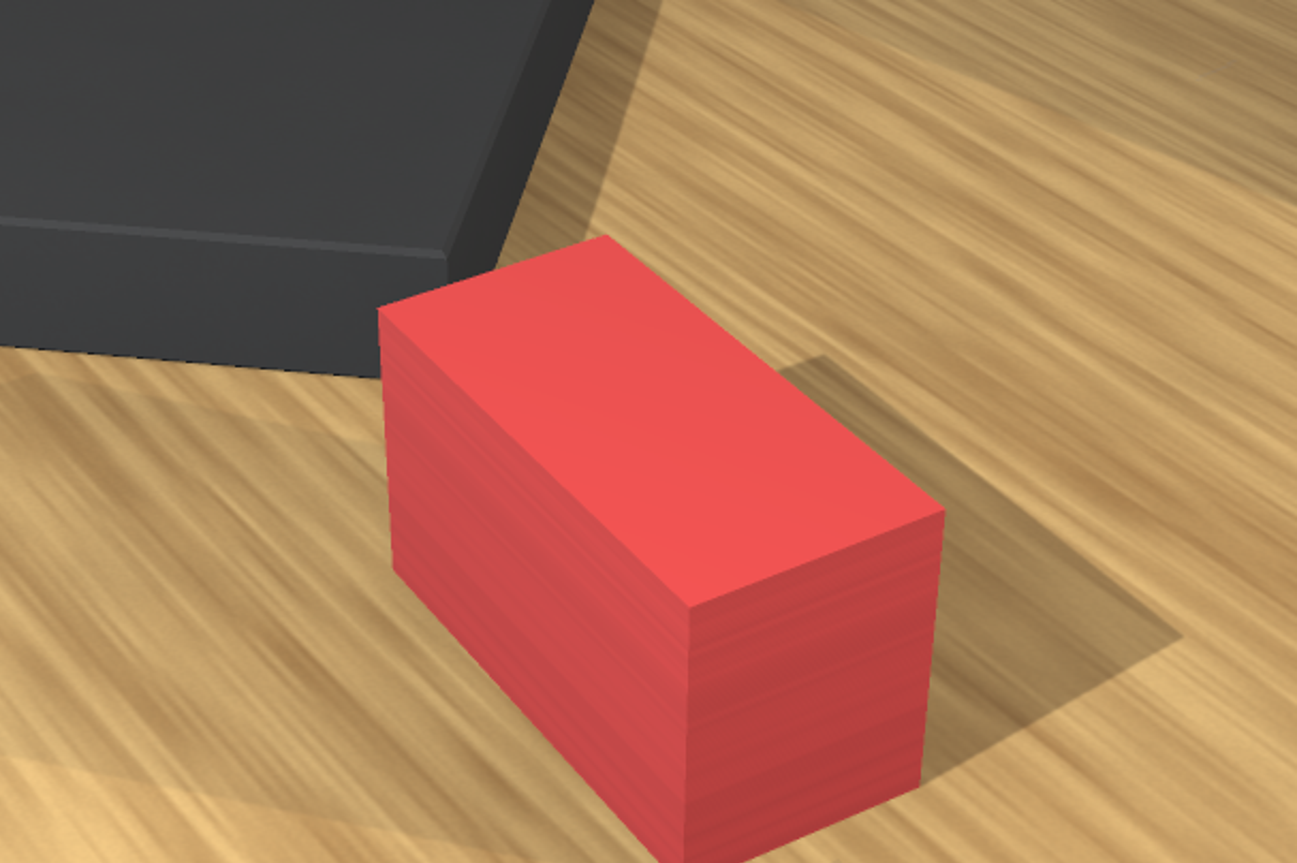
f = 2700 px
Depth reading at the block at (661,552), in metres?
0.262
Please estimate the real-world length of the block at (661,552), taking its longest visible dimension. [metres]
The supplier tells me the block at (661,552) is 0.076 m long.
0.076
